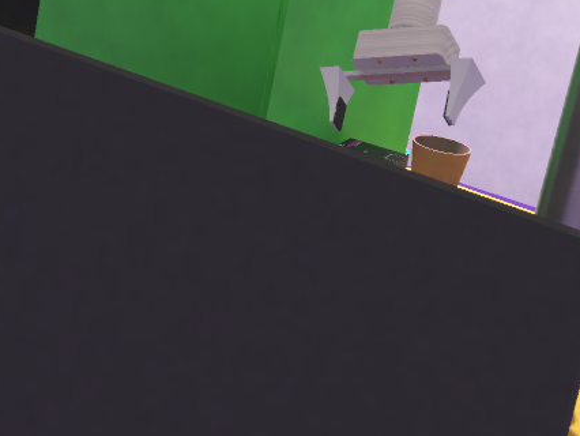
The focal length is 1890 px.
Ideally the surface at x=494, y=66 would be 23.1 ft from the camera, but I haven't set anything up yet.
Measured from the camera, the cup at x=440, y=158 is 8.8 ft away.
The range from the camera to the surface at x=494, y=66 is 17.7 ft.
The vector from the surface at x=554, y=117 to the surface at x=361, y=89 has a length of 10.7 ft.
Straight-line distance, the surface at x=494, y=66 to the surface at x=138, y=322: 12.1 ft.
